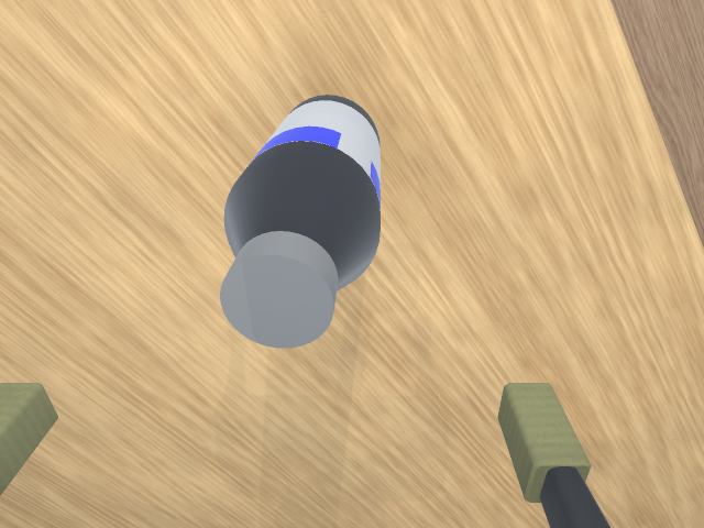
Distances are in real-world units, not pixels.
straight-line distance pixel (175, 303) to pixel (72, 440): 19.1 centimetres
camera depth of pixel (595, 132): 22.8 centimetres
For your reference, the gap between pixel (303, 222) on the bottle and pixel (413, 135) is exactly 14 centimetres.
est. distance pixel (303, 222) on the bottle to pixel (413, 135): 14 centimetres
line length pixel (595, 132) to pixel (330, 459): 33.3 centimetres
